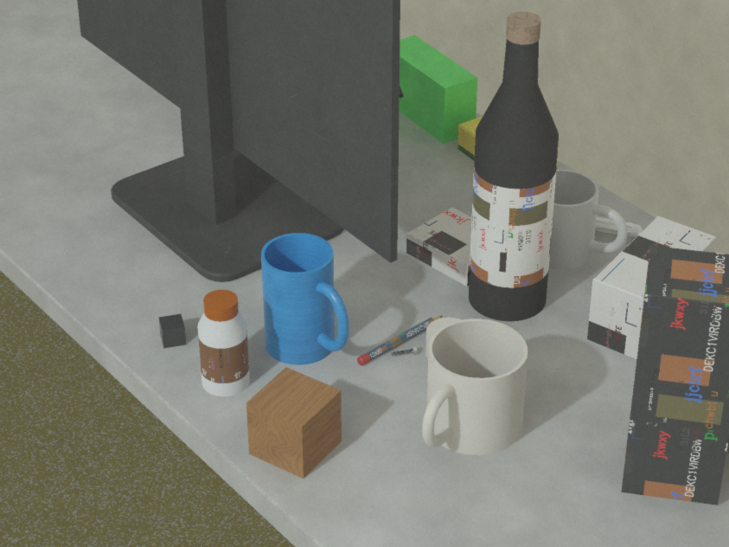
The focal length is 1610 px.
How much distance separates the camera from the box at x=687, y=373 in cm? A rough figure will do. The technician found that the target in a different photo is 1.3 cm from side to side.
126 cm
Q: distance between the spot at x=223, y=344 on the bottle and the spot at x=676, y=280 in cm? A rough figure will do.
41 cm
